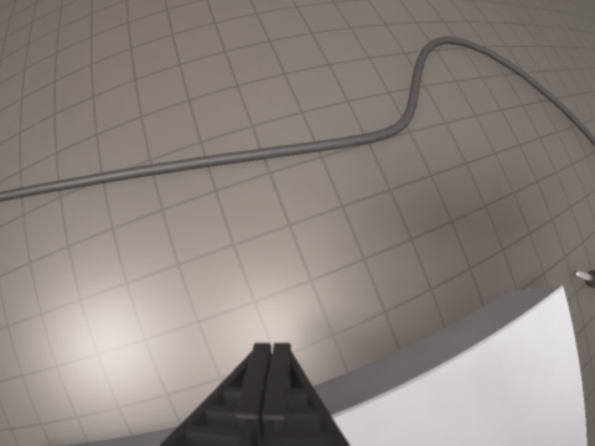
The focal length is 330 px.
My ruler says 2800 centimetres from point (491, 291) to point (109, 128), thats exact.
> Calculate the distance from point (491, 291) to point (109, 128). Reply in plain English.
About 19.4 centimetres, going by the photo. Is 2800 centimetres a typo?
